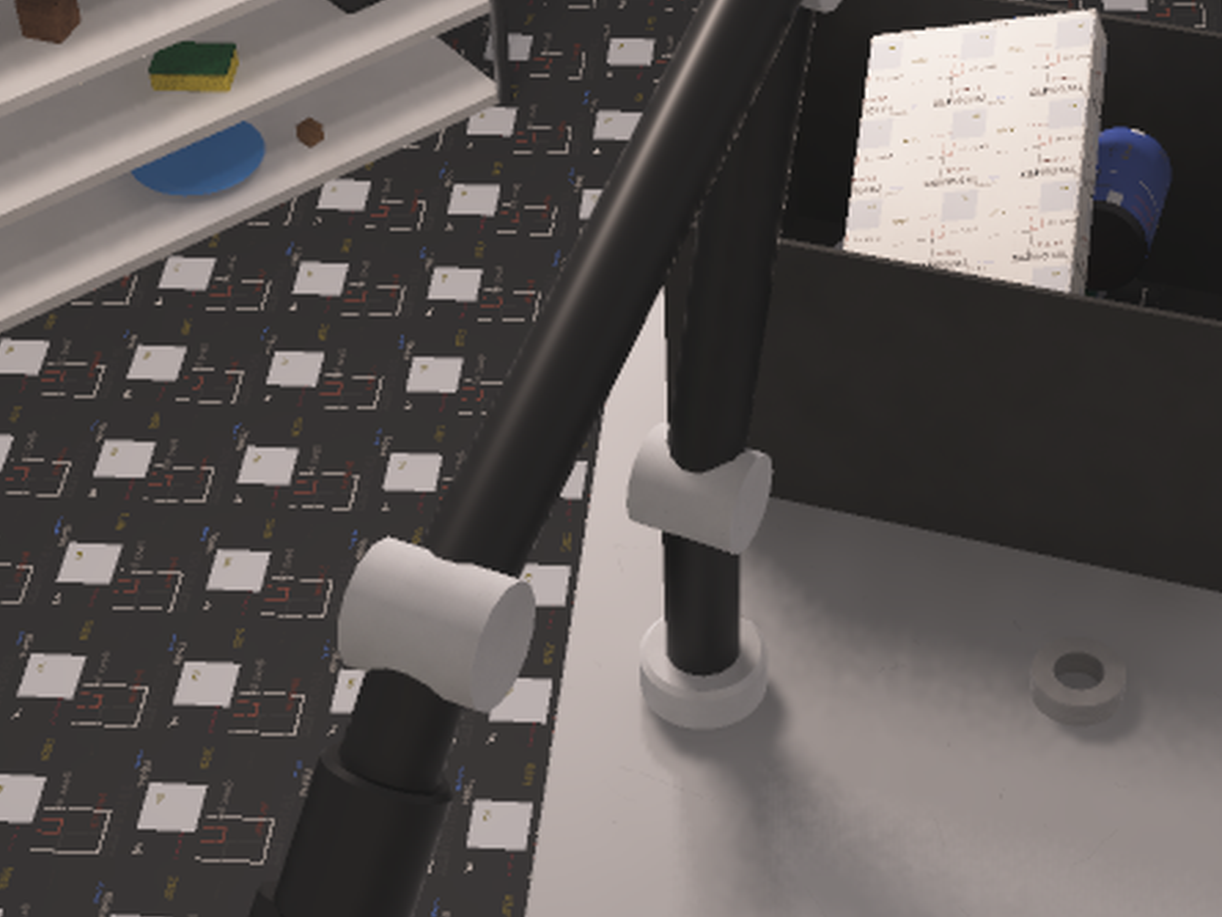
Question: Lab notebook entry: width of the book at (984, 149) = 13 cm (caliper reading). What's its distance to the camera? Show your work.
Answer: Real size ≈ 13.0 cm, as given
Edge pixels: (863, 121), (1097, 153)
Apparent size = √((1097 - 863)² + (153 - 121)²) = 236 px
Focal length ≈ 2590 px
Depth = focal length · real size / apparent size = 2590 · 13.0 / 236 = 142.7 cm
